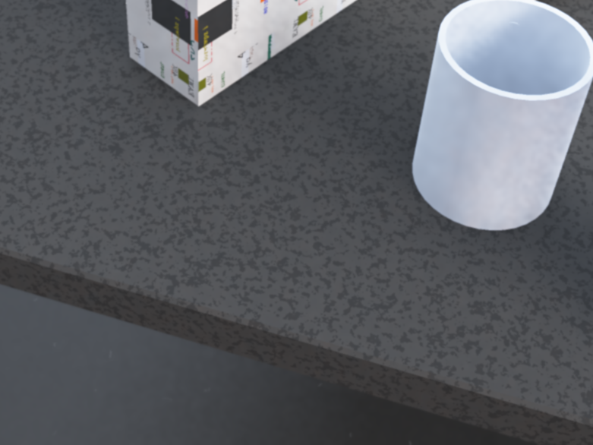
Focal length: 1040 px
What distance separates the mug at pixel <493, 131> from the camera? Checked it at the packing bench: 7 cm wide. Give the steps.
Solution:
True span ≈ 7.0 cm (as stated)
Opposite edges: (428, 86), (571, 136)
Apparent span = sqrt((571 - 428)^2 + (136 - 86)^2) = 151 px
Depth = focal length * true span / apparent span = 1040 * 7.0 / 151 = 48.2 cm
